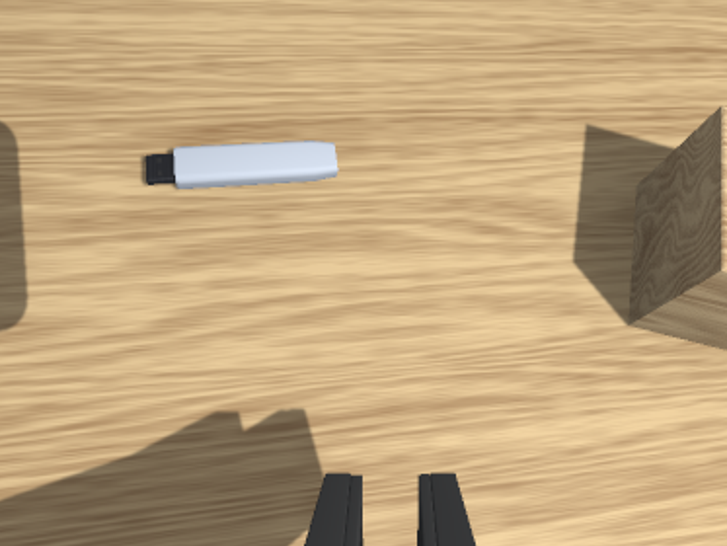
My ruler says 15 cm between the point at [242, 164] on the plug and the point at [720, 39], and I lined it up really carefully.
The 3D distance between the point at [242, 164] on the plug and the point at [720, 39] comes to 15 cm.
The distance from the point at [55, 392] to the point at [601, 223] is 13.2 cm.
